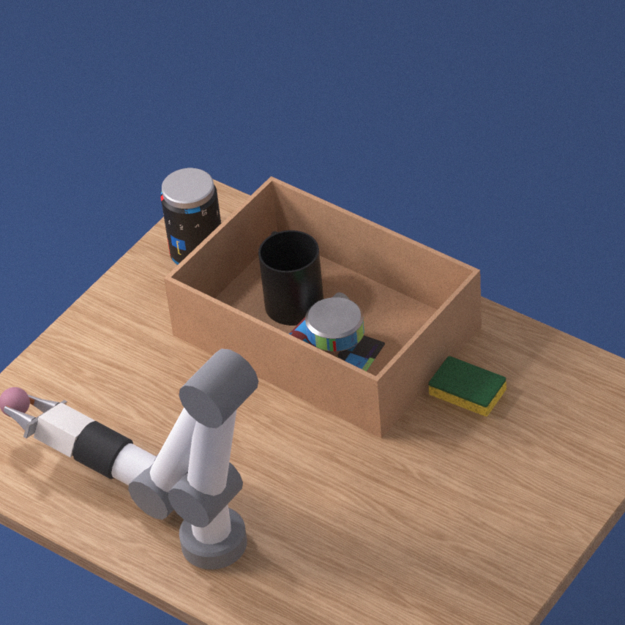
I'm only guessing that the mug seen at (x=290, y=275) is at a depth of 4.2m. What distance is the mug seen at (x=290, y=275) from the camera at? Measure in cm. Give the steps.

Physical span ≈ 14.1 cm
Edges: (286, 231), (295, 325)
Apparent span = √((295 - 286)² + (325 - 231)²) = 94 px
Focal length ≈ 2300 px
Depth = focal length · physical span / apparent span = 2300 · 14.1 / 94 = 345.0 cm
